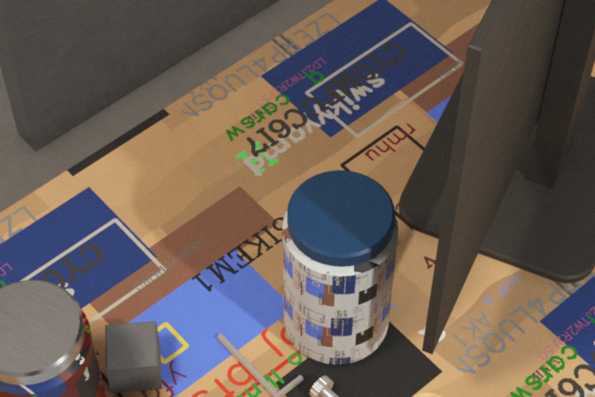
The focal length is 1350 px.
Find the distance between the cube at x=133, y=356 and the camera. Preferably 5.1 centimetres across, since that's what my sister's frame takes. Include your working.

True span ≈ 4.1 cm
Endpoints: (105, 359), (160, 355)
Span in the image = √((160 − 105)² + (359 − 355)²) = 55 px
Depth = focal length × true span ÷ span in the image = 1350 × 4.1 ÷ 55 = 100.6 cm
